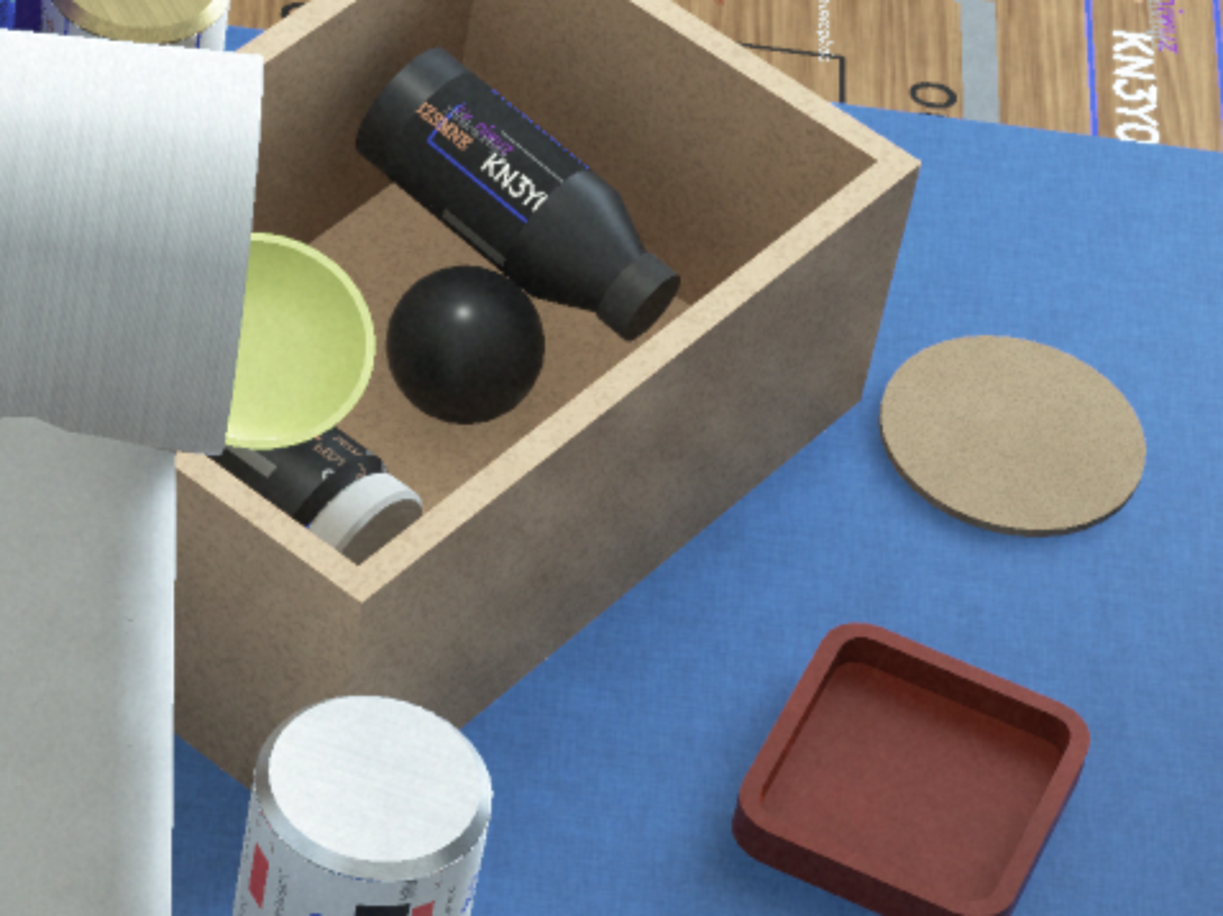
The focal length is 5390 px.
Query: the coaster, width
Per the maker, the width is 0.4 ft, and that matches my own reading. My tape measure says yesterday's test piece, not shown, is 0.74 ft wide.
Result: 0.4 ft
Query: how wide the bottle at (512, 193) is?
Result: ~0.2 ft
